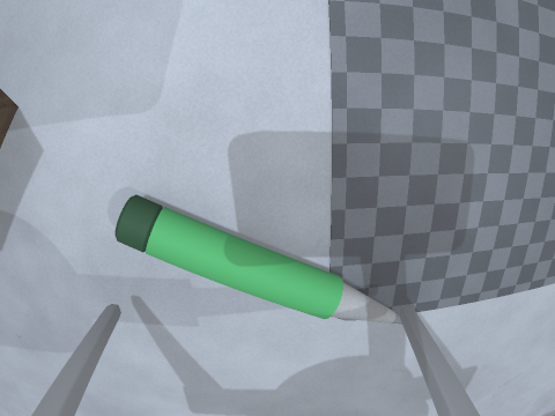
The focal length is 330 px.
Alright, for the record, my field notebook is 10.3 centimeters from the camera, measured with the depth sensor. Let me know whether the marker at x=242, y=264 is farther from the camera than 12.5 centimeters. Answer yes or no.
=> No
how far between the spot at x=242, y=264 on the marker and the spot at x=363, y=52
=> 6.7 centimeters
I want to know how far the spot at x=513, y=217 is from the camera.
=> 10.4 centimeters
